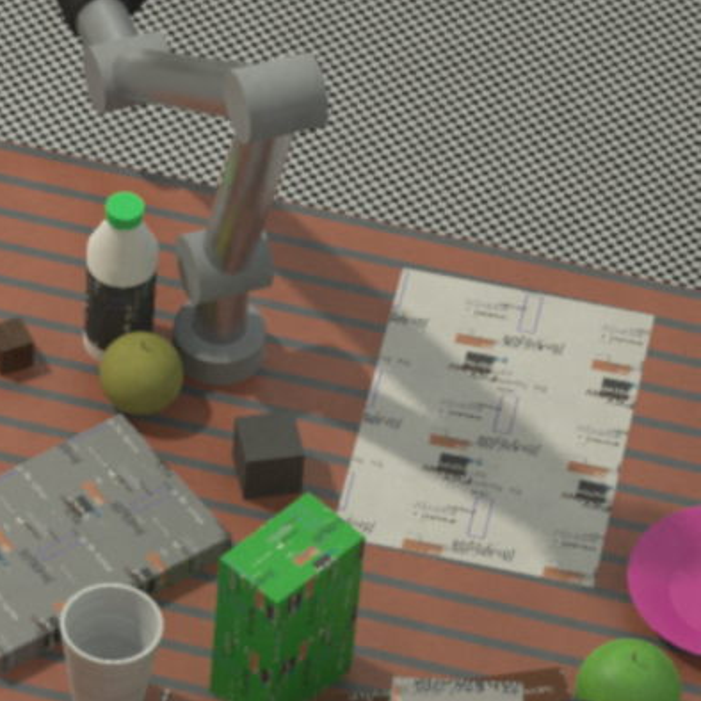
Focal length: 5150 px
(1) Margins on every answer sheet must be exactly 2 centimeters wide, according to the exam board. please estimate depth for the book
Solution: 406 centimeters
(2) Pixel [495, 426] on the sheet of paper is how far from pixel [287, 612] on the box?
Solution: 39 centimeters
